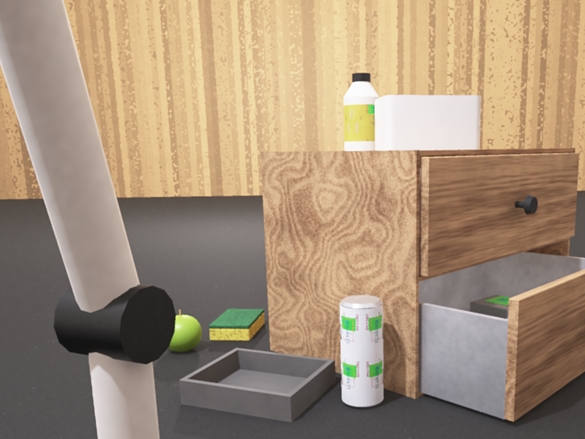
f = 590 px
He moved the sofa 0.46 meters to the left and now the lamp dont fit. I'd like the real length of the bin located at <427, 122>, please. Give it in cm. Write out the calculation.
Distance from the camera: about 84.4 cm
Edges: (375, 122), (479, 122)
Size in pixels = 479 - 375 = 104 px
Actual size = distance from the camera * size in pixels / focal length = 84.4 * 104 / 590 = 14.9 cm
